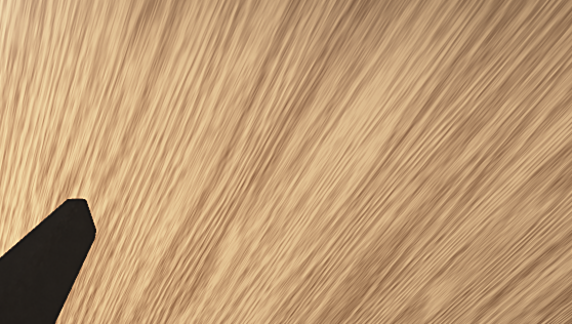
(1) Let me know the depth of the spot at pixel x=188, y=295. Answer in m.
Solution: 0.301
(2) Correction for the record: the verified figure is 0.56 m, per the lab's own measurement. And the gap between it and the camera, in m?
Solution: 0.56
